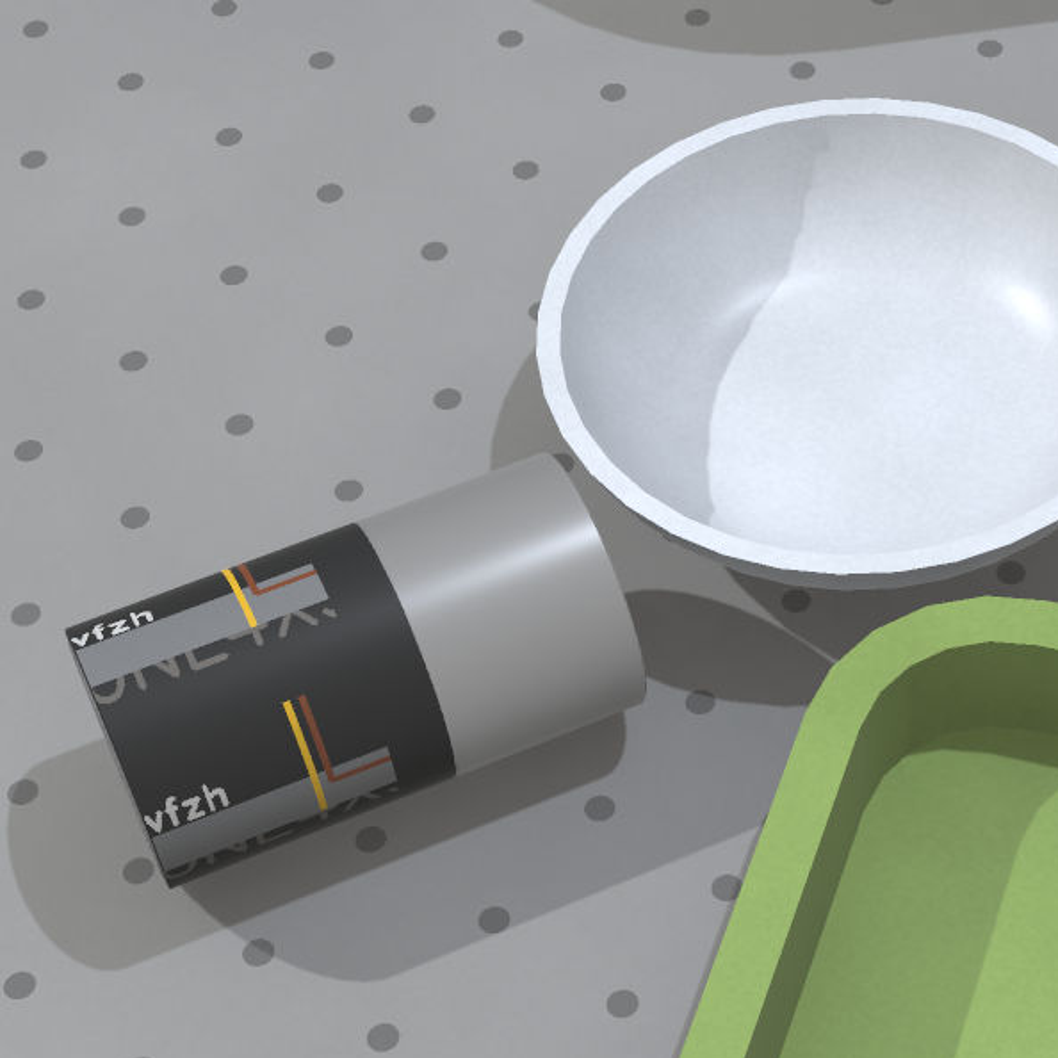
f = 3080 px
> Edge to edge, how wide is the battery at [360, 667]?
Around 32 millimetres.
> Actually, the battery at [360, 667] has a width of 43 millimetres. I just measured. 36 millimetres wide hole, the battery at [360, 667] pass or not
No.
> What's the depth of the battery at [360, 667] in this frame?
Around 472 millimetres.
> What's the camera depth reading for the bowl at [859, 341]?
Around 557 millimetres.
